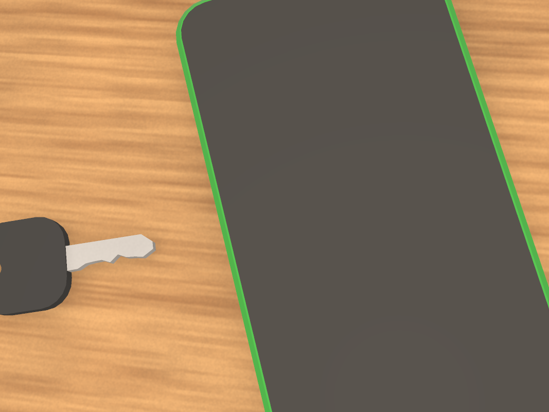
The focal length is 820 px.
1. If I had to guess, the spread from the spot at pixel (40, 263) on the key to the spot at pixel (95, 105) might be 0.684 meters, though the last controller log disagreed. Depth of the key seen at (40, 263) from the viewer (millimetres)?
228 millimetres.
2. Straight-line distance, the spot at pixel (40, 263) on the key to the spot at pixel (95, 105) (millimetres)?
48 millimetres.
